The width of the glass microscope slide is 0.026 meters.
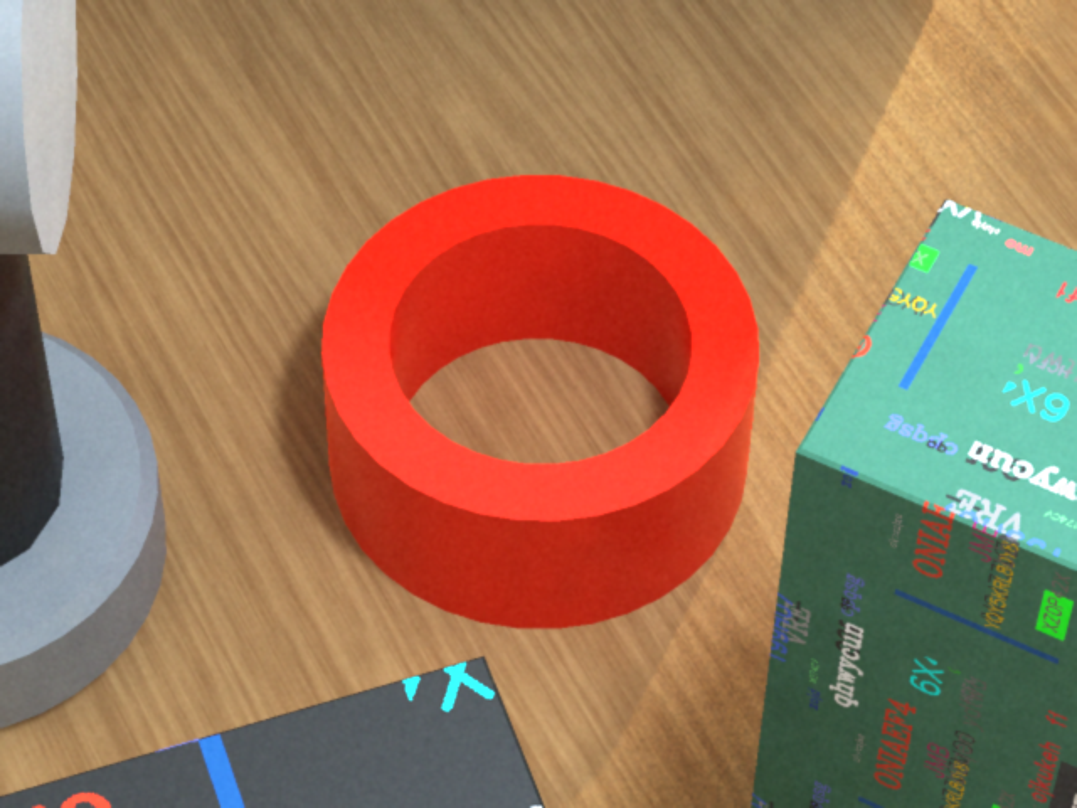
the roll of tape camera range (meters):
0.875
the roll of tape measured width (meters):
0.106
